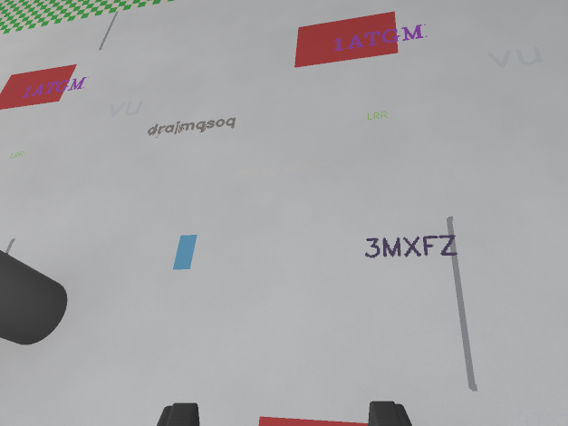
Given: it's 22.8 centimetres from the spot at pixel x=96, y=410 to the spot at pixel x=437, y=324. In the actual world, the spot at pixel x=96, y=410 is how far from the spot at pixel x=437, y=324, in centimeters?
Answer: 22.8
